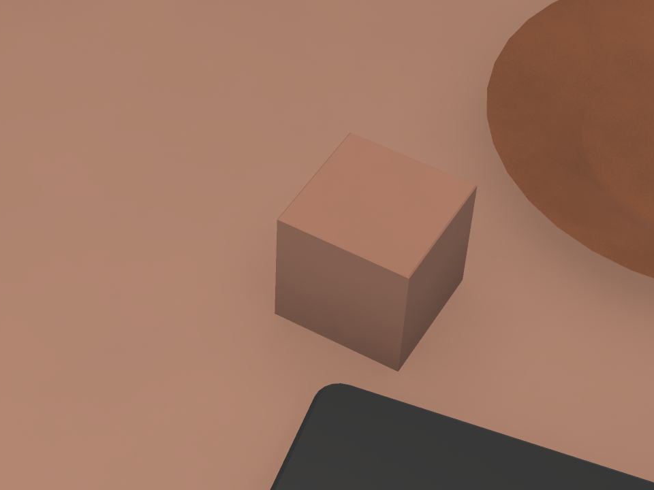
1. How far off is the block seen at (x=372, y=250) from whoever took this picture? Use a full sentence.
The block seen at (x=372, y=250) is at a depth of 21.2 inches.
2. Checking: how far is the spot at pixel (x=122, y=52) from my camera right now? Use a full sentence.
The depth at the spot at pixel (x=122, y=52) is 26.7 inches.
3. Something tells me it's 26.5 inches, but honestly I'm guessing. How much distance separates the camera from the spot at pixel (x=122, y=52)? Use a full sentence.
Seen from the camera, the spot at pixel (x=122, y=52) lies at a depth of 26.7 inches.
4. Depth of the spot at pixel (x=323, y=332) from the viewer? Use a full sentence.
In camera coordinates, the spot at pixel (x=323, y=332) has a depth of 22.6 inches.
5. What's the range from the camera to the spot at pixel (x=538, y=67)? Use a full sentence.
Relative to the camera, the spot at pixel (x=538, y=67) sits at a depth of 26 inches.
